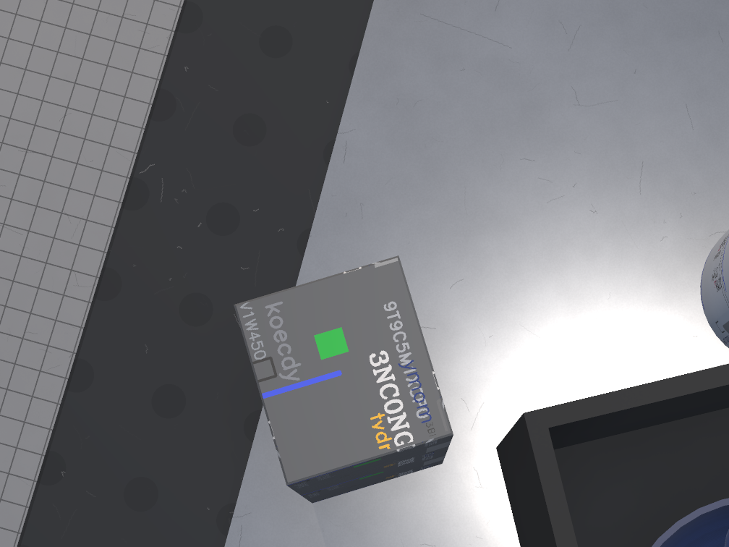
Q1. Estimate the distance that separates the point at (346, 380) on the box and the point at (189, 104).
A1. 28.1 centimeters

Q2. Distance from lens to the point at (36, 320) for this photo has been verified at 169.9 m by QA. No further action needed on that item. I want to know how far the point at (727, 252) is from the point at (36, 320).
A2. 93.1 centimeters

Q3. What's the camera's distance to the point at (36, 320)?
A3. Roughly 169.9 centimeters. The 169.9 m figure must have the wrong number or unit.

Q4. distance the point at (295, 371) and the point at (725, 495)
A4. 29.1 centimeters

